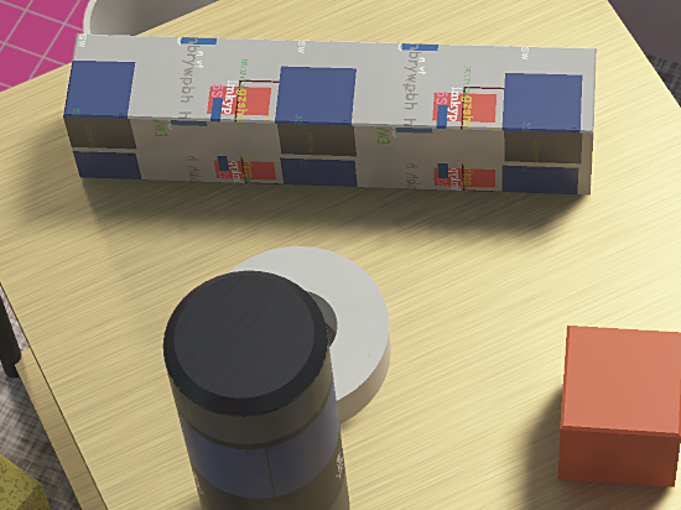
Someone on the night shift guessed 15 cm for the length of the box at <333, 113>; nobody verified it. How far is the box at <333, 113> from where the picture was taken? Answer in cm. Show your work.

Real span ≈ 20.1 cm
Edge pixels: (66, 103), (593, 121)
Span in the image = √((593 − 66)² + (121 − 103)²) = 527 px
Focal length ≈ 2440 px
Depth = focal length × real span / span in the image = 2440 × 20.1 / 527 = 93.1 cm
